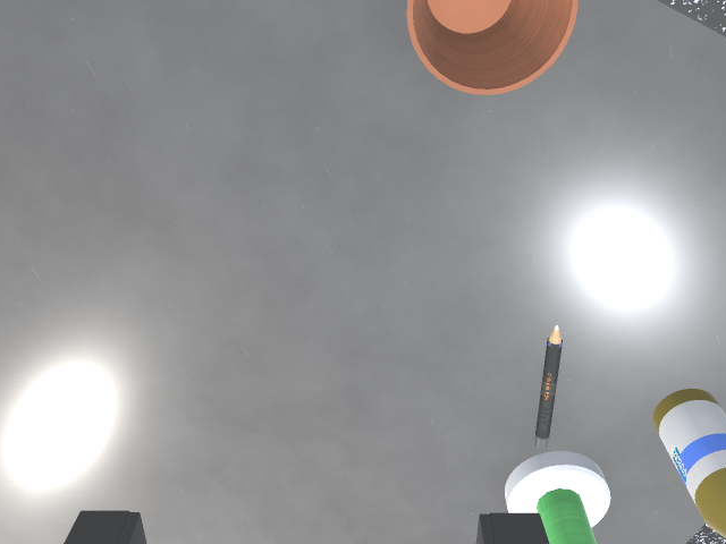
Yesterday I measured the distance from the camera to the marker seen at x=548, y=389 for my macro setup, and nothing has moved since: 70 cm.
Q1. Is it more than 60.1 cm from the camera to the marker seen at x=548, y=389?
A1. Yes.

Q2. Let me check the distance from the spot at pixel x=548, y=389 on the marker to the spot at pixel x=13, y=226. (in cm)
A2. 52.5

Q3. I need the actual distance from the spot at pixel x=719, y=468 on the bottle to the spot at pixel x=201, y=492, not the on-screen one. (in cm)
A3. 52.7

